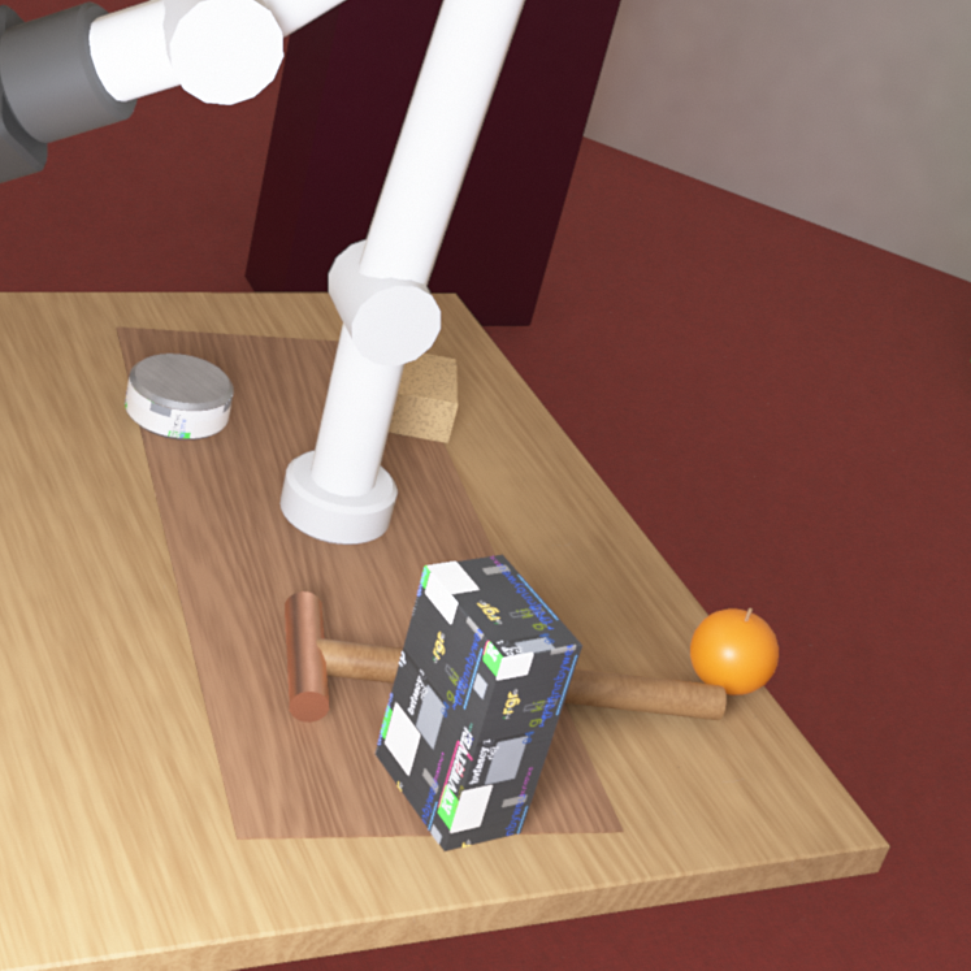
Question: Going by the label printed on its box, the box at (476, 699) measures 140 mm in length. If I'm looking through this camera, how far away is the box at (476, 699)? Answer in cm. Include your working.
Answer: Actual size = 14.0 cm, as given
Endpoints: (439, 845), (514, 566)
Size in the image = sqrt((514 - 439)**2 + (845 - 566)**2) = 289 px
Focal length ~ 1910 px
Depth = focal length * actual size / size in the image = 1910 * 14.0 / 289 = 92.5 cm
